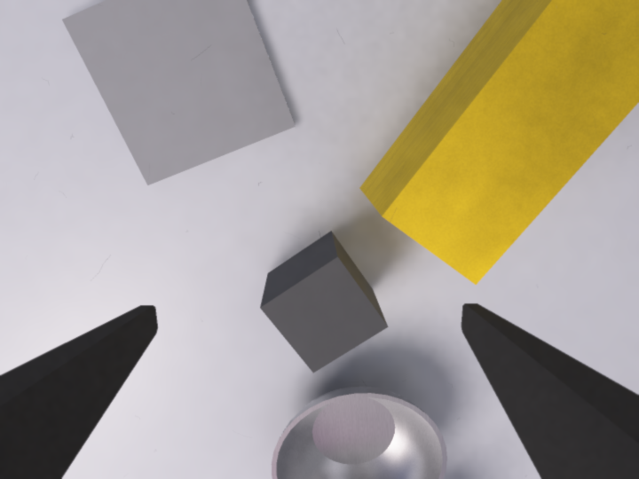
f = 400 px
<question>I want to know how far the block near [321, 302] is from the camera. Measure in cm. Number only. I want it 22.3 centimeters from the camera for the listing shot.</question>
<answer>20.3</answer>
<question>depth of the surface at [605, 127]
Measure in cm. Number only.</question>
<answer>16</answer>
